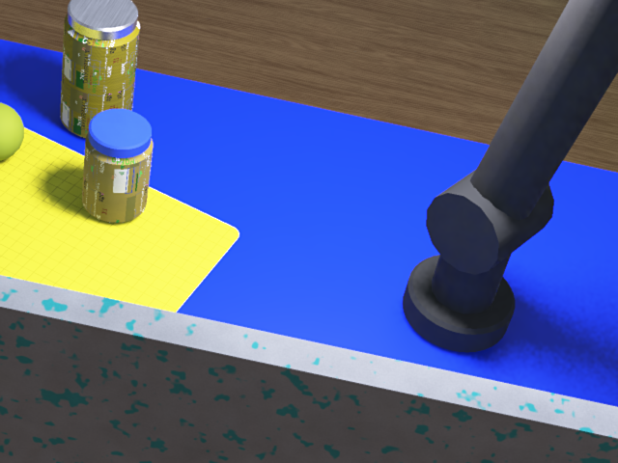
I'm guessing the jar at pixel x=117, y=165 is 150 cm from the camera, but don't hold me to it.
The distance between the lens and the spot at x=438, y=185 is 149 cm.
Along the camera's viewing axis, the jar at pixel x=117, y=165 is 130 cm out.
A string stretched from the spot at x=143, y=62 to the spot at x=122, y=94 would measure 159 cm.
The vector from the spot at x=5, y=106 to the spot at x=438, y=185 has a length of 48 cm.
